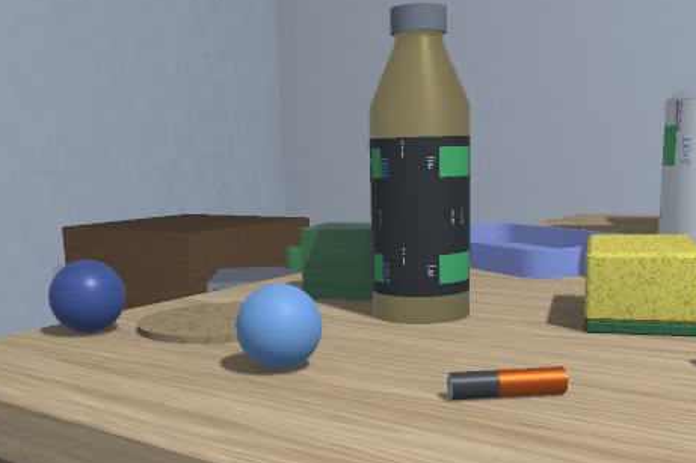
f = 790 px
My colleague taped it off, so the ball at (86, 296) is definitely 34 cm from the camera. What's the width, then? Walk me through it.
Distance ≈ 34.0 cm (your figure)
Endpoints: (49, 296), (124, 296)
Apparent span = 124 - 49 = 75 px
True span = distance × apparent span / focal length = 34.0 × 75 / 790 = 3.2 cm
